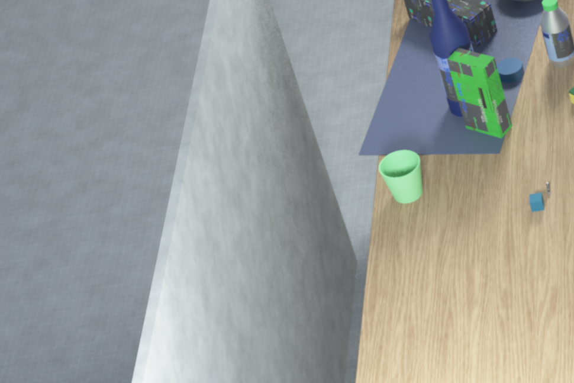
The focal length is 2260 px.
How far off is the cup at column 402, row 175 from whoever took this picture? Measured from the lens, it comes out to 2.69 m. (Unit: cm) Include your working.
Depth ~ 269.0 cm (given)
There's nothing to calculate: the depth is 269.0 cm.
